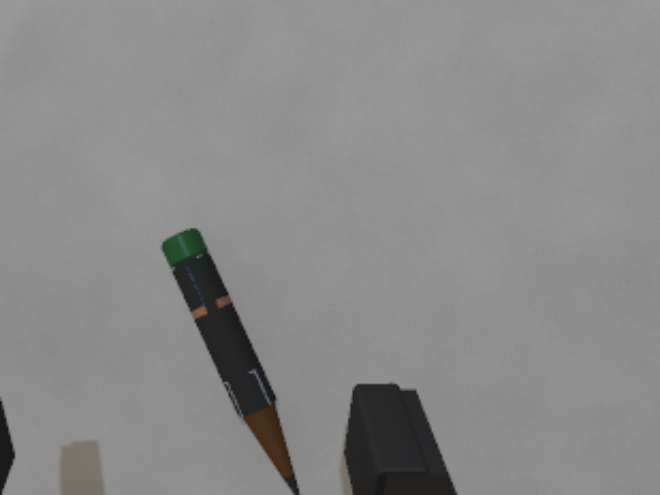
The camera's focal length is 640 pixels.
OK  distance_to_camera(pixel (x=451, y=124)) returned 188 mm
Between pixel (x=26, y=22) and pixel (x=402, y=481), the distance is 188 mm.
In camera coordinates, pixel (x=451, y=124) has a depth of 188 mm.
